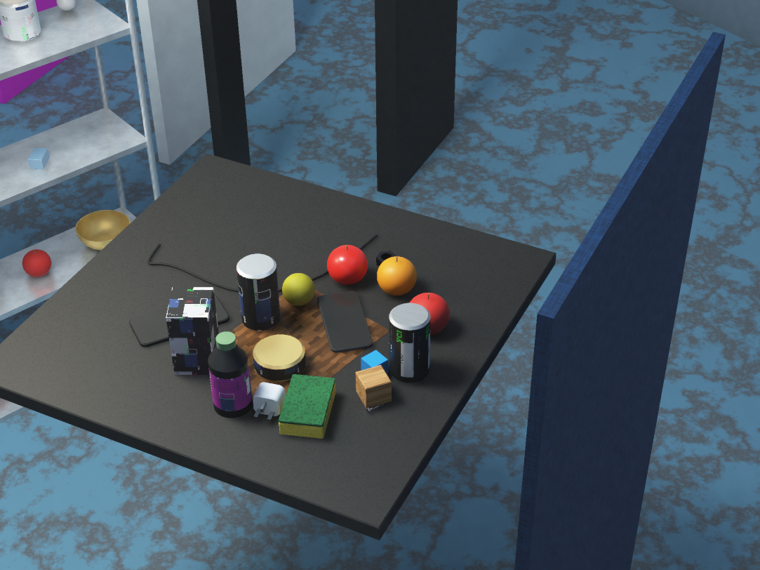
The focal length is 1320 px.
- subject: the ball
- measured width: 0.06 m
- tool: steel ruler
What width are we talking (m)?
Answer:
0.06 m
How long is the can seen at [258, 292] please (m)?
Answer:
0.14 m
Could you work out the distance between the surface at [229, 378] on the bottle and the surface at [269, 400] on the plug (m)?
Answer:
0.08 m
